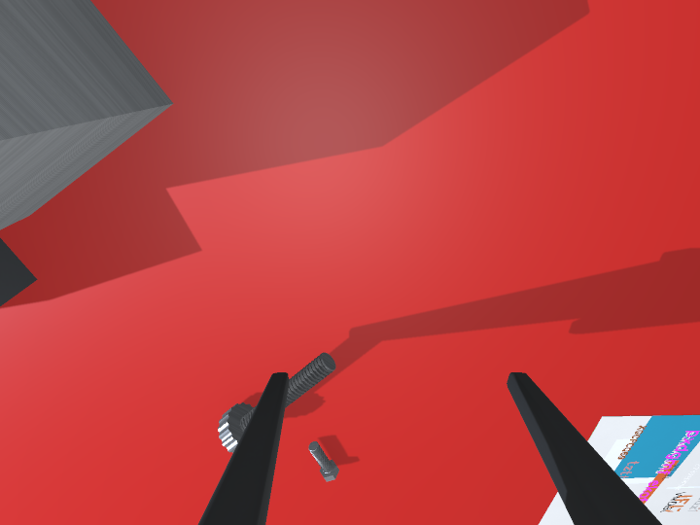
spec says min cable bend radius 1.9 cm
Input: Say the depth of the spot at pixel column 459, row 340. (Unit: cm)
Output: Around 14.2 cm.
